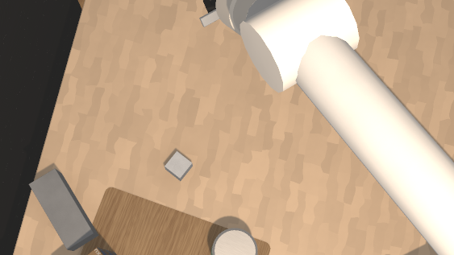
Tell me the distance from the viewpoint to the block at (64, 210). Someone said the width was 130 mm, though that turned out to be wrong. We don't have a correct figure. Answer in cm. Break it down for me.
Actual size ≈ 5.7 cm
Opposite edges: (49, 218), (78, 201)
Apparent size = √((78 - 49)² + (218 - 201)²) = 34 px
Focal length ≈ 630 px
Depth = focal length × actual size / apparent size = 630 × 5.7 / 34 = 105.6 cm
